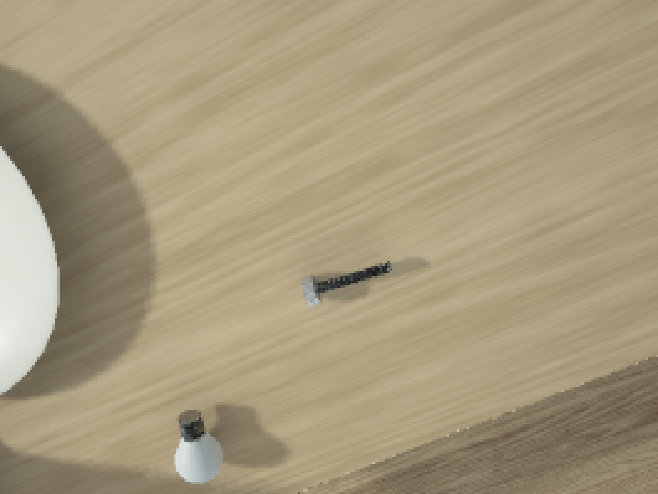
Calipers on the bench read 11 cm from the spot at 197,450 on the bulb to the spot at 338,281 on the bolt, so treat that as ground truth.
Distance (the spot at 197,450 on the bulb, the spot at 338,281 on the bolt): 11 cm
